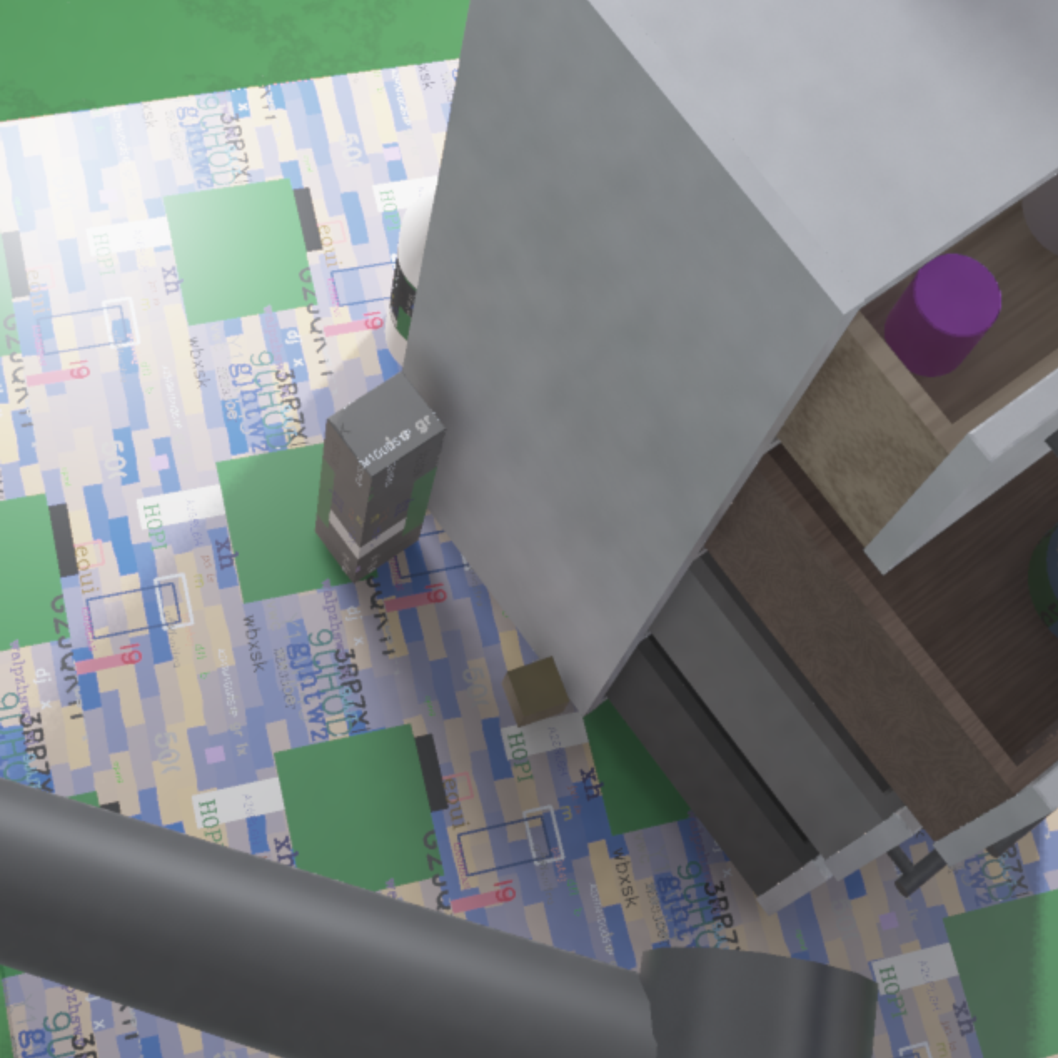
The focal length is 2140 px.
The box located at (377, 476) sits 106.8cm from the camera.
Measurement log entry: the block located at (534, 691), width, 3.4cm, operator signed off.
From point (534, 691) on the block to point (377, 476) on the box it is 21.5cm.
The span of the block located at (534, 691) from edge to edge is 3.4cm.
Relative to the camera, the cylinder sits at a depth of 89.5cm.
